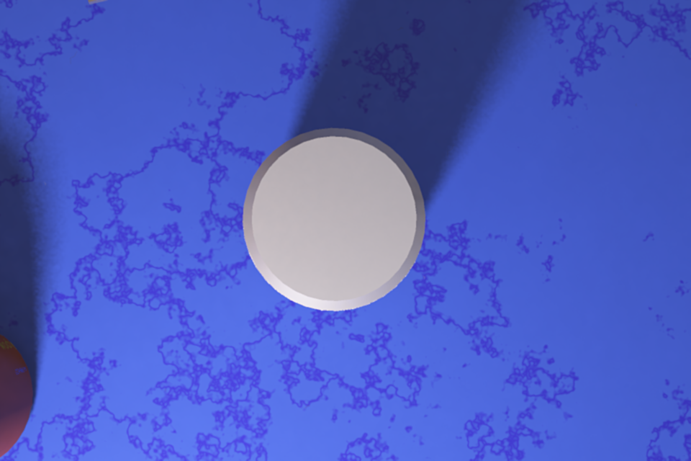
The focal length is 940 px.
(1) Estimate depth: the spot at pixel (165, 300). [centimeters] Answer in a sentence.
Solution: The spot at pixel (165, 300) is at a depth of 48.4 cm.
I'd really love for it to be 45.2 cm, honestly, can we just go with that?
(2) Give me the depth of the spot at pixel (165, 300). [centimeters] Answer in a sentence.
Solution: The spot at pixel (165, 300) has a depth from the camera of 48.4 cm.
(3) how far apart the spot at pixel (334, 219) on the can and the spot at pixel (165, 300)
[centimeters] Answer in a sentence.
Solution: From the spot at pixel (334, 219) on the can to the spot at pixel (165, 300) it is 14.5 cm.
